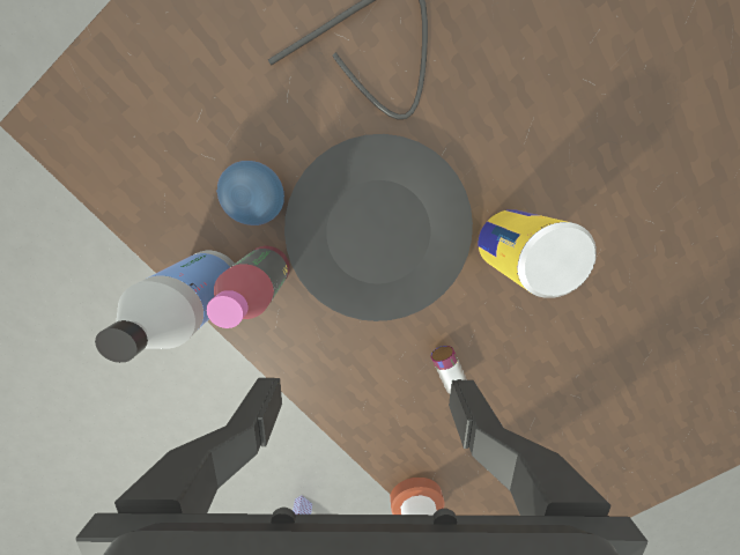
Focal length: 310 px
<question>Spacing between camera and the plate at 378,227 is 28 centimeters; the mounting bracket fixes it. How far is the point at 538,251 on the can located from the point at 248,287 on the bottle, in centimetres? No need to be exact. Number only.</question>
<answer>20</answer>
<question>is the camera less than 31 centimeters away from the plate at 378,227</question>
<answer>Yes.</answer>
